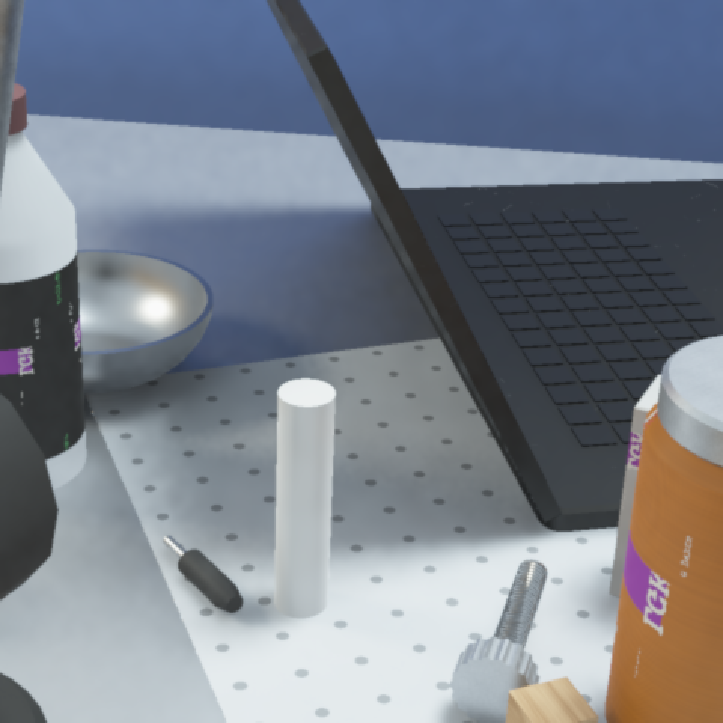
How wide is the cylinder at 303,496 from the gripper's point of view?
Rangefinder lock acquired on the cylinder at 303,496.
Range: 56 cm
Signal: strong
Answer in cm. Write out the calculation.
Distance from the camera ≈ 56.0 cm (as stated)
Edge pixels: (276, 498), (330, 499)
Span in pixels = √((330 - 276)² + (499 - 498)²) = 54 px
Focal length ≈ 1570 px
Actual span = distance from the camera · span in pixels / focal length = 56.0 · 54 / 1570 = 1.9 cm
